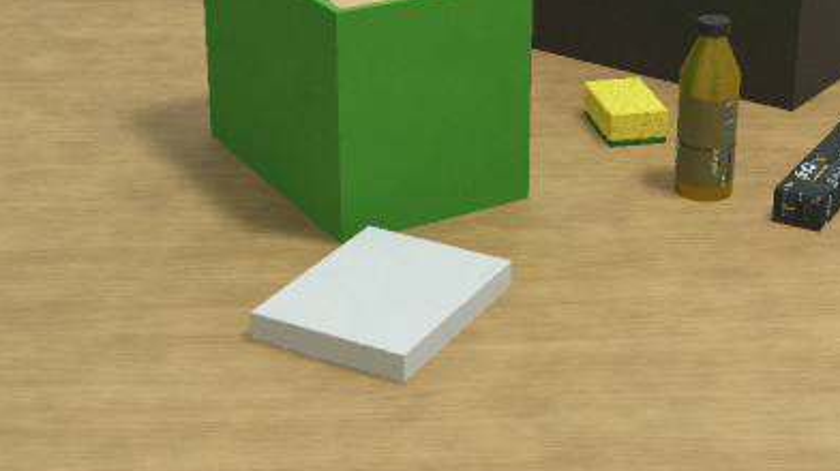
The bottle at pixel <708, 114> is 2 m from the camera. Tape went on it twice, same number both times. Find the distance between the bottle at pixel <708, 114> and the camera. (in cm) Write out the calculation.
Depth = 200.0 cm (from the question)
There's nothing to calculate: the depth is 200.0 cm.
